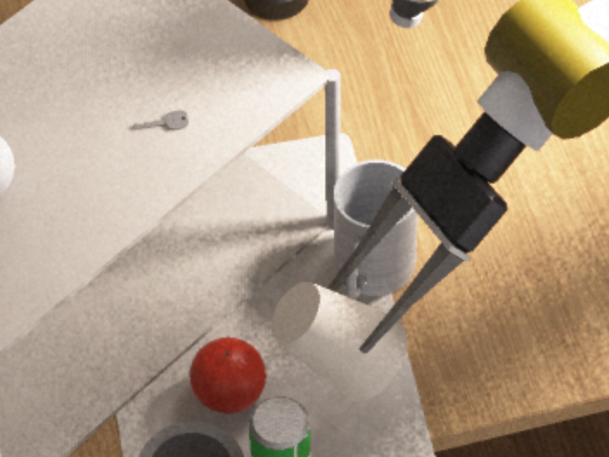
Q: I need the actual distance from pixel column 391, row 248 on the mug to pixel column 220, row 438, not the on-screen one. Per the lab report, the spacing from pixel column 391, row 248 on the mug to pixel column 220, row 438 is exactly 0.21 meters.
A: 0.21 meters
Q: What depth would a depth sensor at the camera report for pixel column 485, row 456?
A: 2.41 meters
